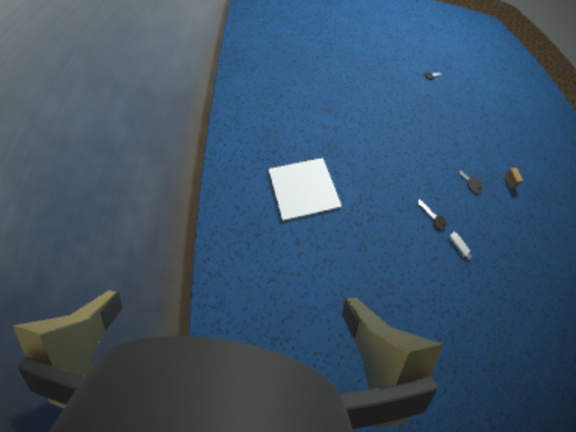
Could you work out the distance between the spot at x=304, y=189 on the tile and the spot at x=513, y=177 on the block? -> 34.6 centimeters or so.
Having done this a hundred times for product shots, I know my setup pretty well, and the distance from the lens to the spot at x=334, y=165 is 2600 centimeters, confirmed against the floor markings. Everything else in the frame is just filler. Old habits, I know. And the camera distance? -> I think there's been a mix-up: it looks like 38.1 centimeters, not 2600 centimeters.
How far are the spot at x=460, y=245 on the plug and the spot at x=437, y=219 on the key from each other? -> About 4.6 centimeters.
